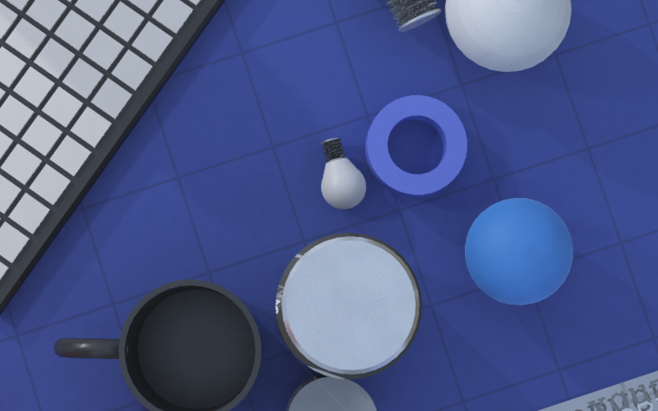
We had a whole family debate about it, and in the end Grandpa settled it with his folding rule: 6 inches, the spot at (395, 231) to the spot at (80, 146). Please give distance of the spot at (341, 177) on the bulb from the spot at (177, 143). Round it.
It comes to 3 inches.
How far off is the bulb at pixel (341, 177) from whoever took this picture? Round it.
The camera is 32 inches from the bulb at pixel (341, 177).
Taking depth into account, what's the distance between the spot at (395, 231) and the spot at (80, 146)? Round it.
You said it's 6 inches.
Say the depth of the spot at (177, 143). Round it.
It's 33 inches away.
